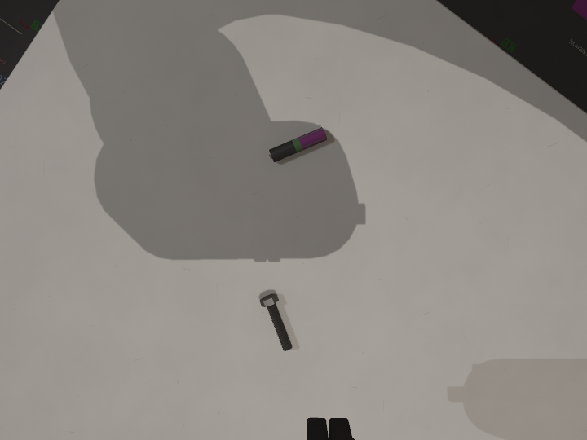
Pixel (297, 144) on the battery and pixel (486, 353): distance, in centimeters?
Approximately 22.3 centimetres

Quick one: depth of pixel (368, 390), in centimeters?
Approximately 31.6 centimetres

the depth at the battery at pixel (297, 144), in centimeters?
Approximately 29.3 centimetres

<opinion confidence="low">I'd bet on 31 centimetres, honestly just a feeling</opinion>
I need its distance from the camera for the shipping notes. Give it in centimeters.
Approximately 29.3 centimetres

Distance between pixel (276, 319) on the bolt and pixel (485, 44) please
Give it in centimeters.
Approximately 26.5 centimetres

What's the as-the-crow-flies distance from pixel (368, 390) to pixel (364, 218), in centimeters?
Approximately 13.9 centimetres

